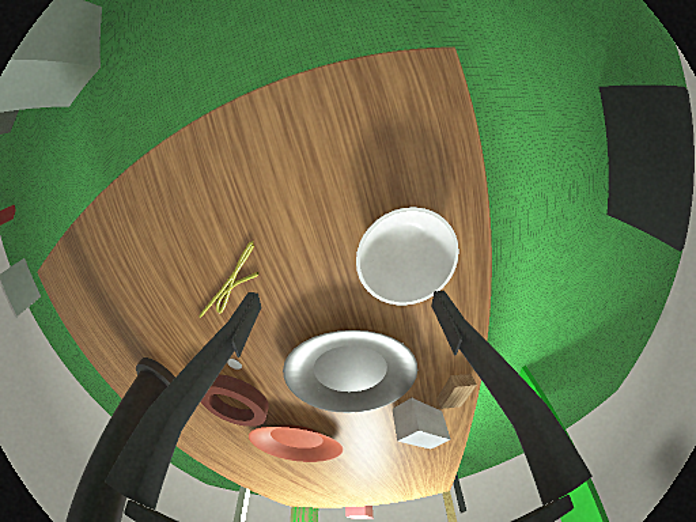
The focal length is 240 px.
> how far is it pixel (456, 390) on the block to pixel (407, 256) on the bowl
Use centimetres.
21.6 cm
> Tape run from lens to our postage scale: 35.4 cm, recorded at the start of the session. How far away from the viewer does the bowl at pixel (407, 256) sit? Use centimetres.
21.7 cm
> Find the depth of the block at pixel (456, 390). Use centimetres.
28.2 cm
